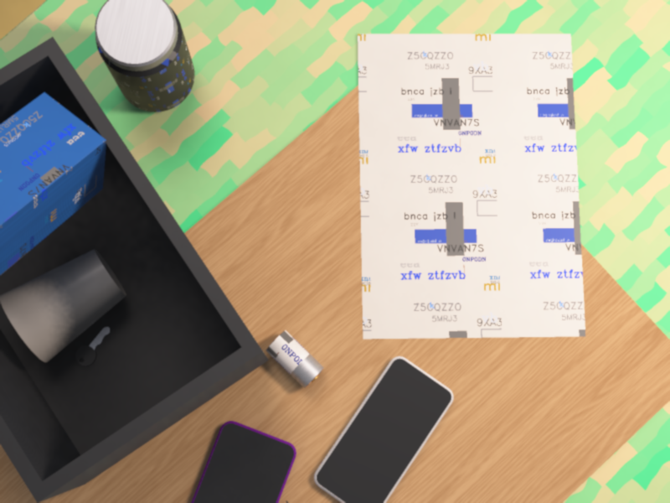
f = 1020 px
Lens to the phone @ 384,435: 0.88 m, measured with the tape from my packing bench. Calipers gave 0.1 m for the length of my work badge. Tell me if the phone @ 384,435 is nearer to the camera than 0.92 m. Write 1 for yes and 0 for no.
1
